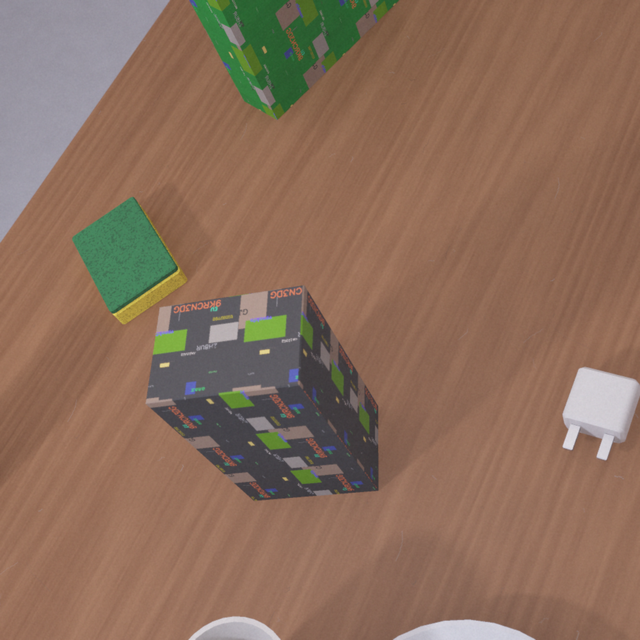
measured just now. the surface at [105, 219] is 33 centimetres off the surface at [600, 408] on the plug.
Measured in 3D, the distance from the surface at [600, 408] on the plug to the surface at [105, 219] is 33 centimetres.
